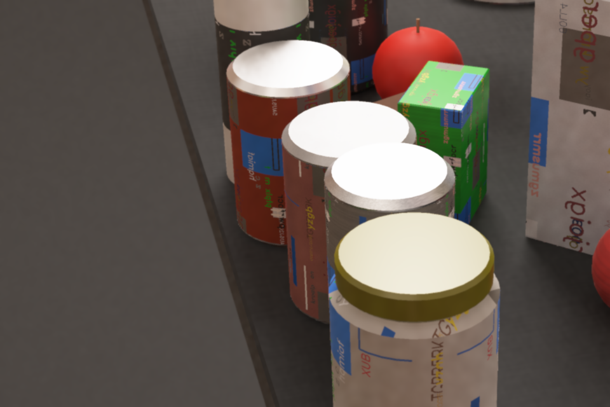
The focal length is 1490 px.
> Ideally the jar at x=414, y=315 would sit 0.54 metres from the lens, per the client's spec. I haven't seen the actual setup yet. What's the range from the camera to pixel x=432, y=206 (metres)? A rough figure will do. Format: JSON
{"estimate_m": 0.73}
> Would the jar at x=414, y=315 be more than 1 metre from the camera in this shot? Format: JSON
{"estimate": false}
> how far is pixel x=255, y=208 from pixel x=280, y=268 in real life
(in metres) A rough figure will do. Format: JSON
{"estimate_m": 0.04}
